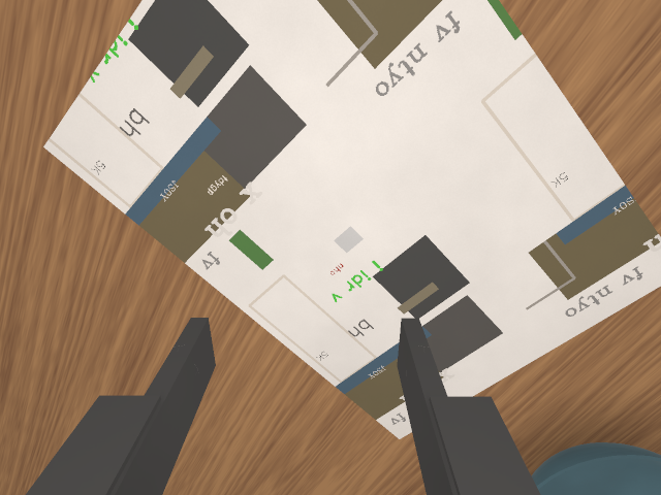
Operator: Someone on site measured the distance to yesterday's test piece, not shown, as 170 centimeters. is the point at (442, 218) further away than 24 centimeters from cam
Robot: No.
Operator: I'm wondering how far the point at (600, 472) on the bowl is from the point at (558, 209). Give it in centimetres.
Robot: 22 centimeters.
